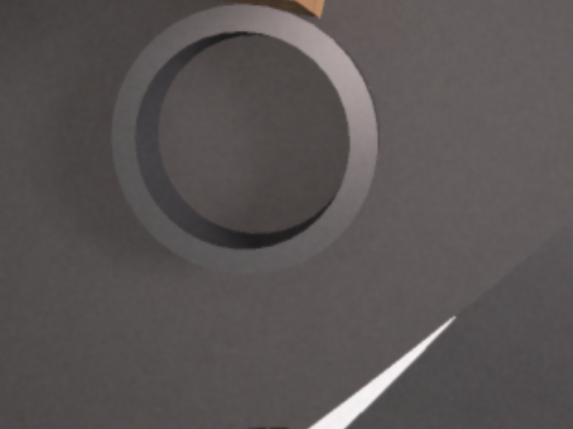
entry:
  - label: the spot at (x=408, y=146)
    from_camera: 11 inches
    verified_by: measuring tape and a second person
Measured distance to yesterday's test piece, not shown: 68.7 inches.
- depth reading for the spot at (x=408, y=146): 11 inches
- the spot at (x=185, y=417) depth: 12.8 inches
